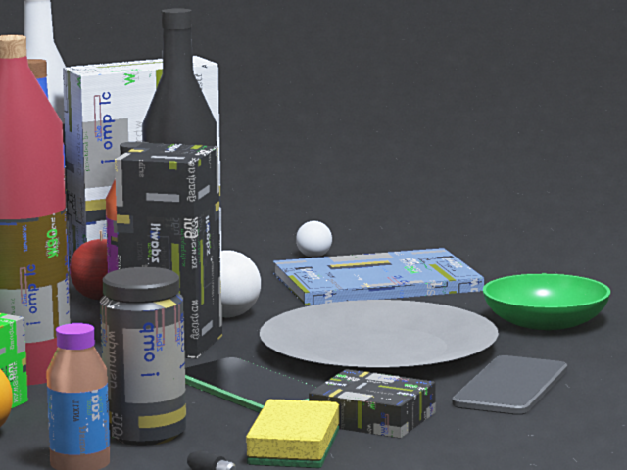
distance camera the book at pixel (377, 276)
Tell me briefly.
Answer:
Looks like 228 cm.
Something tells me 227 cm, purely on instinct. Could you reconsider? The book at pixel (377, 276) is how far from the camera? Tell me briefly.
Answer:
That's 228 cm.
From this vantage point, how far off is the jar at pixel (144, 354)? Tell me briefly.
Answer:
I'd estimate 179 cm.
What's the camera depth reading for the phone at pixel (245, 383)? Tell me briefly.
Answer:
Estimated at 195 cm.
